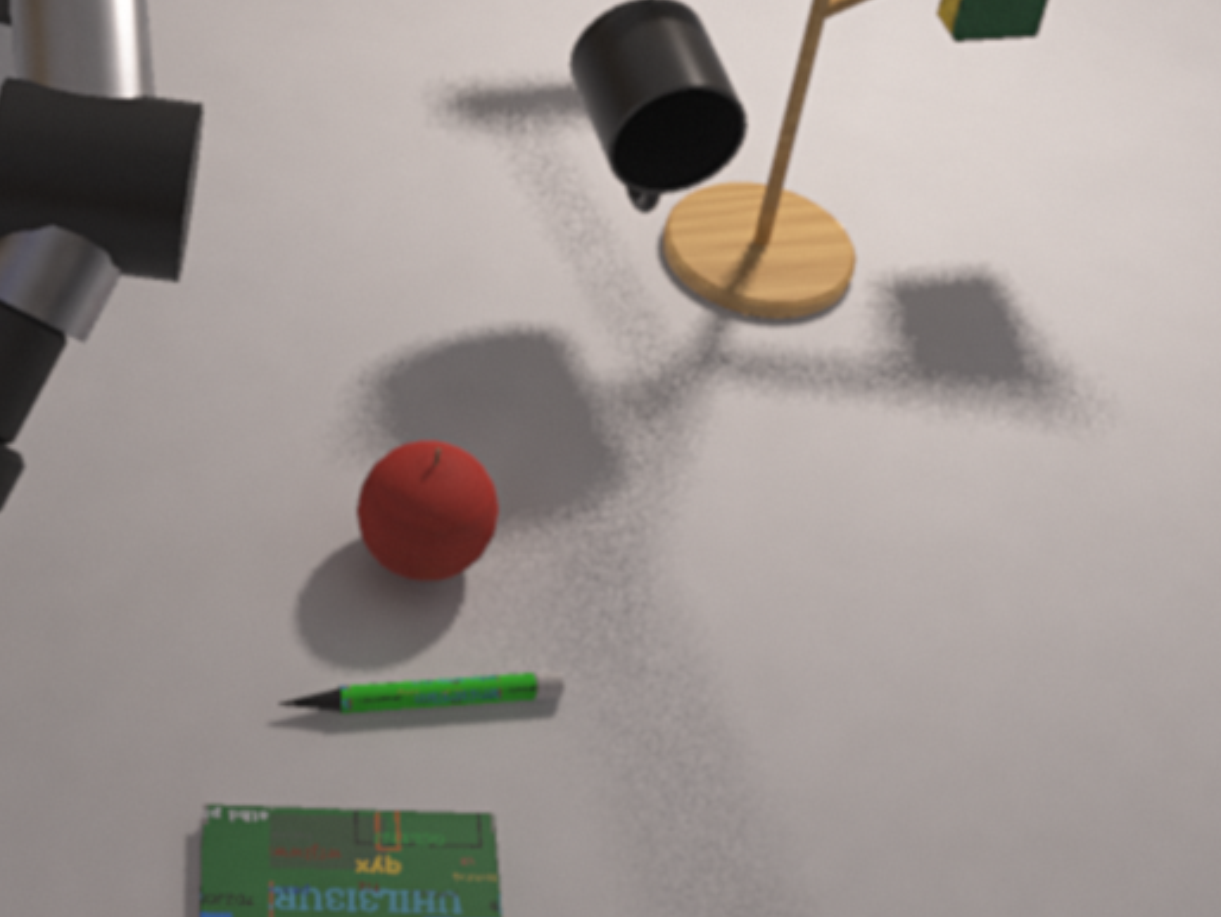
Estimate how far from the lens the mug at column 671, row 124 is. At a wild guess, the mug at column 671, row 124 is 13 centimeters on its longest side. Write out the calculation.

Real span ≈ 11.3 cm
Opposite edges: (614, 9), (699, 184)
Span in pixels = √((699 − 614)² + (184 − 9)²) = 195 px
Focal length ≈ 3040 px
Distance from the camera = focal length × real span ÷ span in pixels = 3040 × 11.3 ÷ 195 = 176.2 cm
